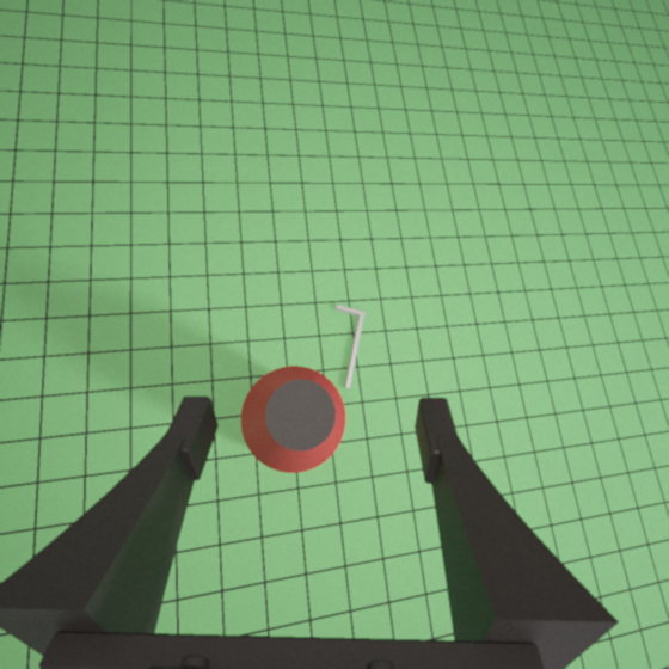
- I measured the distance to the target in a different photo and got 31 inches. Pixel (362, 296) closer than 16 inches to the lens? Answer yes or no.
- Yes
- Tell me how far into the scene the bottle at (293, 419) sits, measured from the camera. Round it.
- Approx. 6 inches
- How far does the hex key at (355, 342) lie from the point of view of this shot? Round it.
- Approx. 12 inches
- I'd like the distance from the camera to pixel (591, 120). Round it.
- Approx. 16 inches
